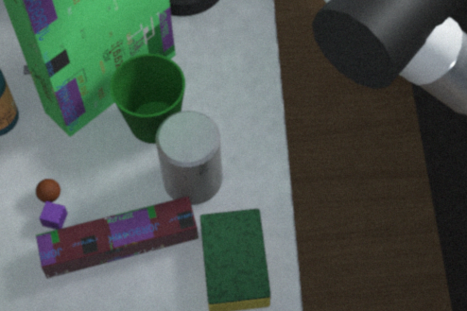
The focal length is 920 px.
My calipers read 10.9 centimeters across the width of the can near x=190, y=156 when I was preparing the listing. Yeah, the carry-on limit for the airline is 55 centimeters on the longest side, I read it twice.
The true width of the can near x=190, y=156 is 10.9 centimeters.
